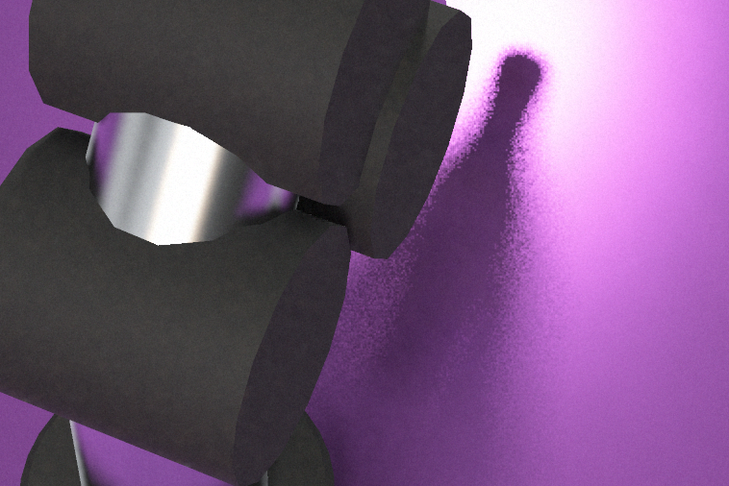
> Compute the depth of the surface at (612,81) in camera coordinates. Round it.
That's 103 cm.
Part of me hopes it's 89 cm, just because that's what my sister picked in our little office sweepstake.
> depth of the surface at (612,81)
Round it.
Around 103 cm.
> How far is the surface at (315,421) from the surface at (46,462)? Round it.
Somewhere around 13 cm.
